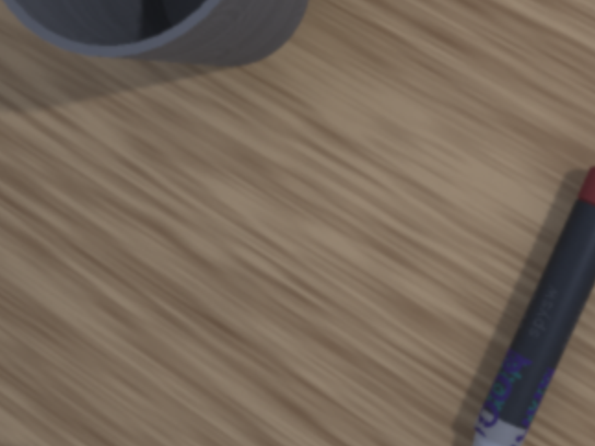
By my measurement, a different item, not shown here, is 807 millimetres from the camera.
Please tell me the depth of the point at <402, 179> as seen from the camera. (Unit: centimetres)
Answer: 33.4 centimetres.
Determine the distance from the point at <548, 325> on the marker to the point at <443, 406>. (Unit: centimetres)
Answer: 5 centimetres.
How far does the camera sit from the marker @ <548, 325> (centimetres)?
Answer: 30.3 centimetres.
